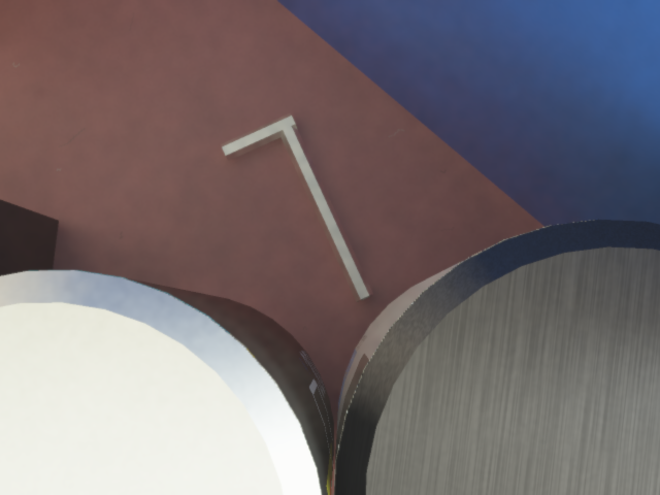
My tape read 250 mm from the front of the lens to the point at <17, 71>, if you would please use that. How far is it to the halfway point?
125 mm.
